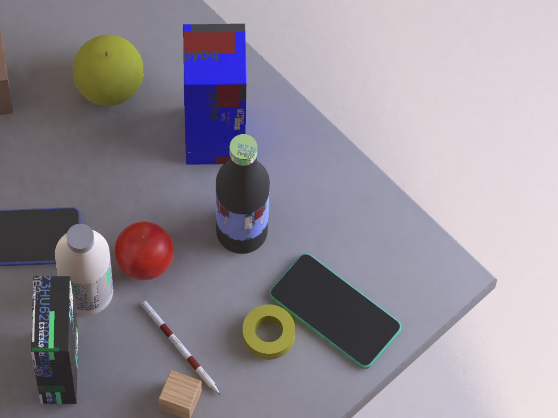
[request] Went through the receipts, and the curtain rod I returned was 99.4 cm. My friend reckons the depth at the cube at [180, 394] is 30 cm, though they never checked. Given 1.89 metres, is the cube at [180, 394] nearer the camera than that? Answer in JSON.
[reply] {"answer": false}
